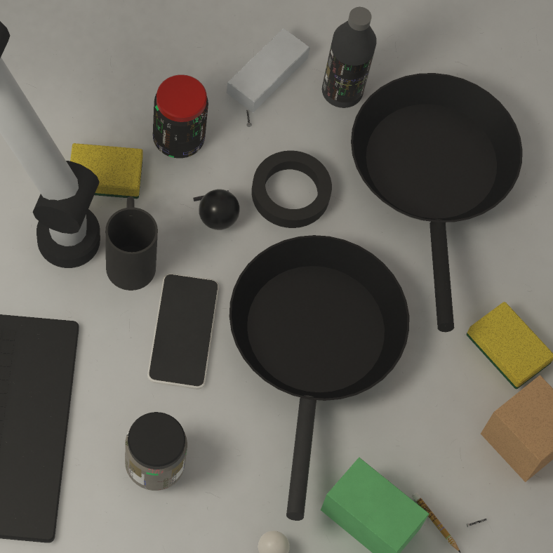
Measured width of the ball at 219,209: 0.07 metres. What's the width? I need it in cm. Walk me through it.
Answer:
Physical size ≈ 7.0 cm, as given
So the width is 7.0 cm.
